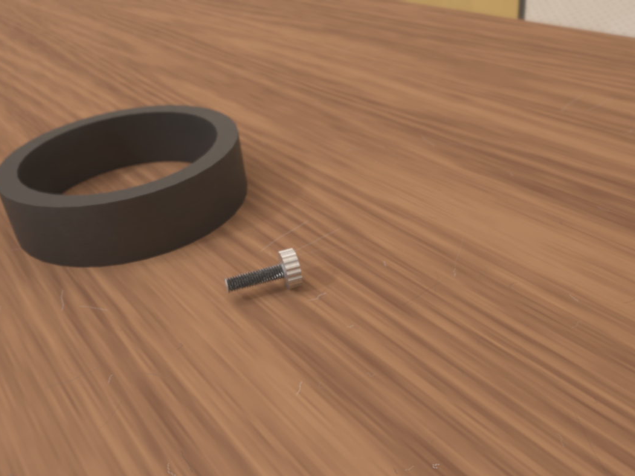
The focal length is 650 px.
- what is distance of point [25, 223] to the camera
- 9 inches
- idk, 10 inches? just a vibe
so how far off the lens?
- 9 inches
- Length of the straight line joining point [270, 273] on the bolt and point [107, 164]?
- 5 inches
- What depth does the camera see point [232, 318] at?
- 8 inches
